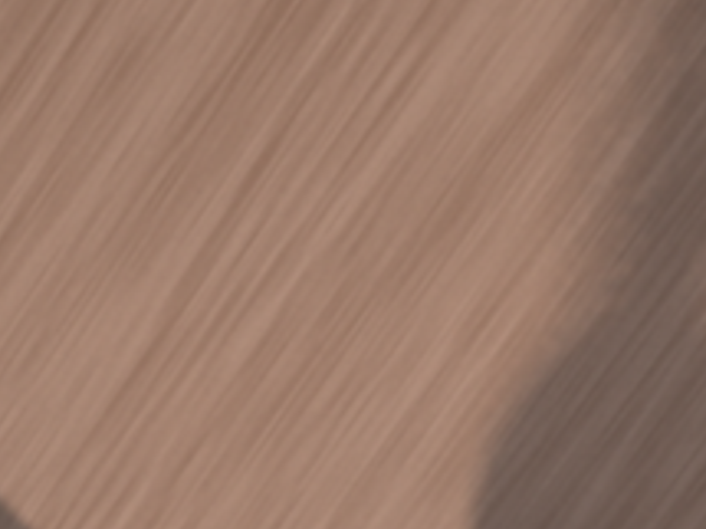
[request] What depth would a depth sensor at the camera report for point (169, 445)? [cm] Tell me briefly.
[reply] The distance from the camera to point (169, 445) is 17.5 cm.
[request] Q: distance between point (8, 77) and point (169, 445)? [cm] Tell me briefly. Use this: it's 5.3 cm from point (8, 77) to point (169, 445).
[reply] The 3D distance between point (8, 77) and point (169, 445) comes to 5.3 cm.
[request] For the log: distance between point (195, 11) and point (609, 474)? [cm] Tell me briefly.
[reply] In the real scene, point (195, 11) and point (609, 474) are separated by 8.2 cm, point to point.
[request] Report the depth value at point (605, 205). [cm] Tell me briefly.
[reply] The distance from the camera to point (605, 205) is 16.7 cm.
